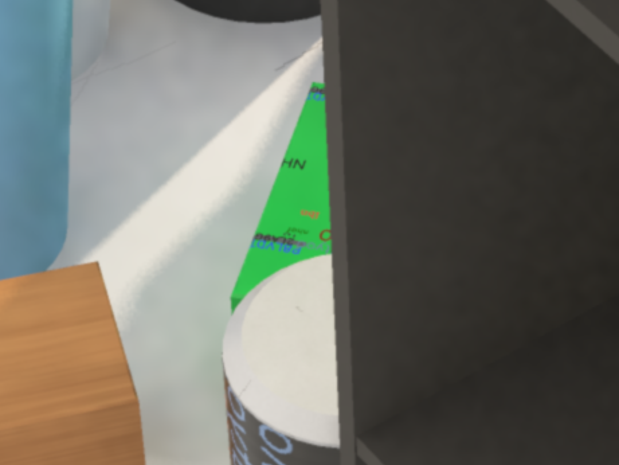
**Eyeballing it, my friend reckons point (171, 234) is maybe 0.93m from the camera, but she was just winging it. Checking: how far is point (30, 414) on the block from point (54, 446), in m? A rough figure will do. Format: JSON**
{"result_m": 0.01}

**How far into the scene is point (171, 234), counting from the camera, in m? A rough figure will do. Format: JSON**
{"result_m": 0.91}

